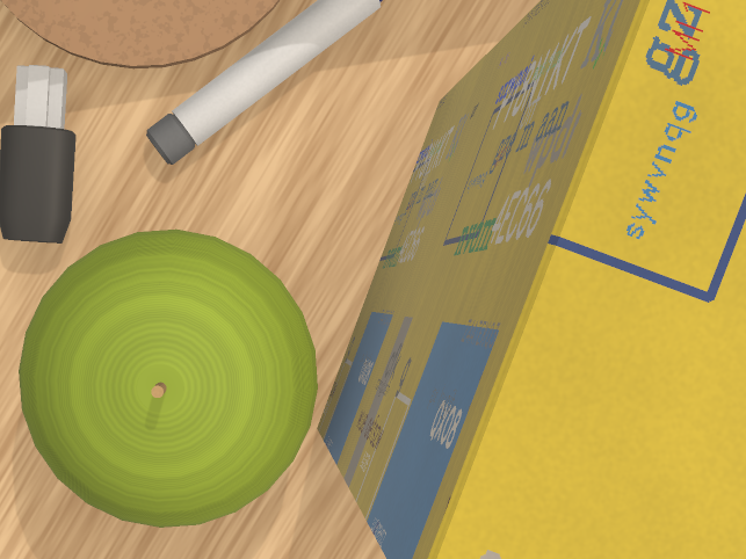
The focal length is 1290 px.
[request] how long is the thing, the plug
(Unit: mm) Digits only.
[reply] 43
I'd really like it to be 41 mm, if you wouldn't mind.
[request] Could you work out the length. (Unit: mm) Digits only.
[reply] 43
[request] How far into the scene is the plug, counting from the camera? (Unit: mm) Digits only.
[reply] 317
